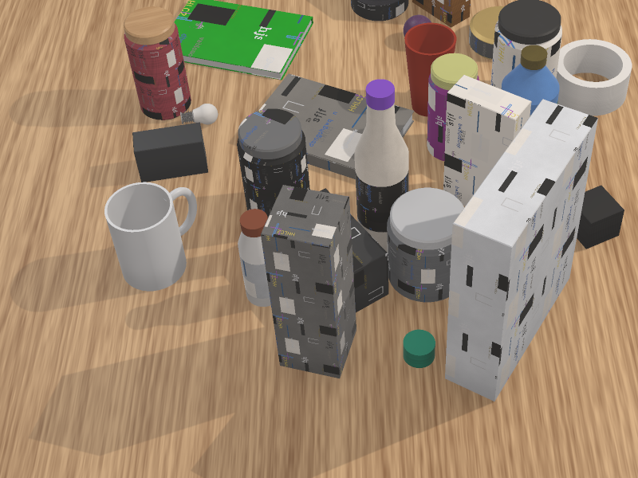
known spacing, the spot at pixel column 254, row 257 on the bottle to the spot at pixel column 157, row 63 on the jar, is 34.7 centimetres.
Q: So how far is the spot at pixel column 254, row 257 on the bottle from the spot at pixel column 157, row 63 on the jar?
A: 34.7 centimetres
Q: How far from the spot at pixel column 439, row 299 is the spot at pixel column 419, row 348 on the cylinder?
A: 8.4 centimetres
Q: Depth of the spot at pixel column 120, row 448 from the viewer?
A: 113.3 centimetres
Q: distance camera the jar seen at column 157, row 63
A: 138.9 centimetres
